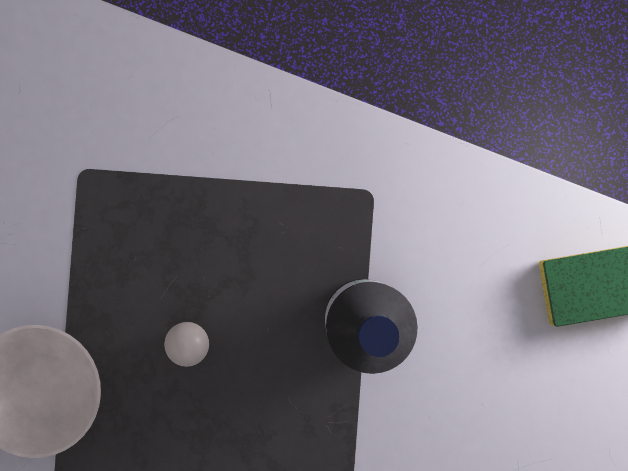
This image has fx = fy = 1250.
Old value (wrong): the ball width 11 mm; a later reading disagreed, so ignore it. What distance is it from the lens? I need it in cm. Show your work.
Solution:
Physical span ≈ 4.2 cm
Edge pixels: (171, 360), (202, 328)
Span in the image = sqrt((202 - 171)^2 + (360 - 328)^2) = 45 px
Distance = focal length * physical span / span in the image = 1250 * 4.2 / 45 = 116.7 cm
